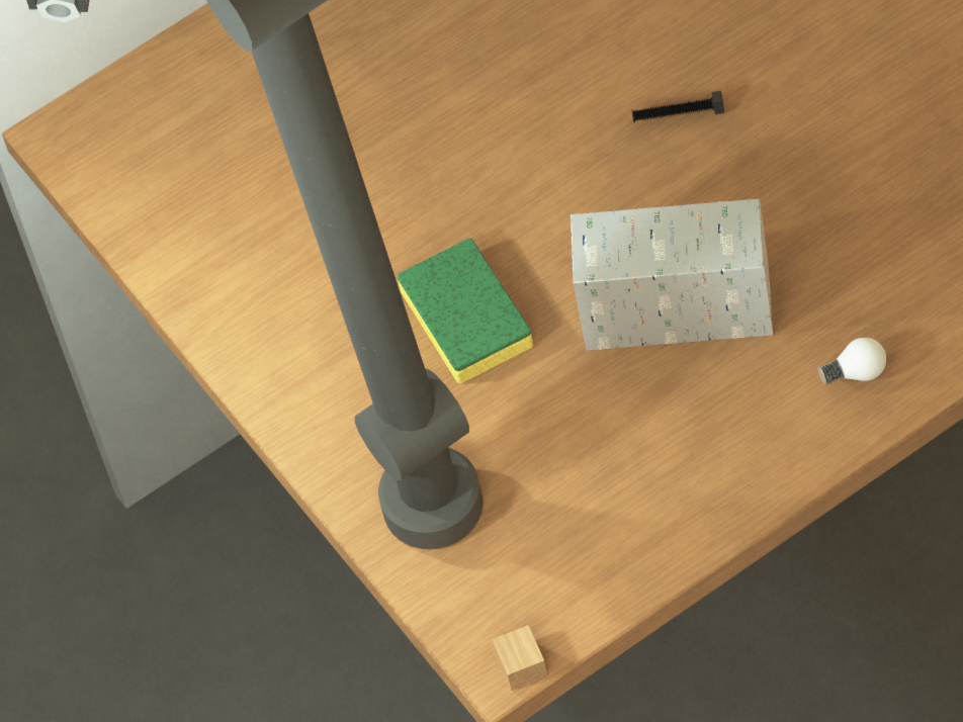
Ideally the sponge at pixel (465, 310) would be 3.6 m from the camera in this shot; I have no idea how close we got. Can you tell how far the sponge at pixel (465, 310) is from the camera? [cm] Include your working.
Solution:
Actual size ≈ 7.4 cm
Opposite edges: (427, 334), (502, 287)
Apparent size = sqrt((502 - 427)^2 + (334 - 287)^2) = 89 px
Focal length ≈ 4820 px
Depth = focal length * actual size / apparent size = 4820 * 7.4 / 89 = 400.8 cm
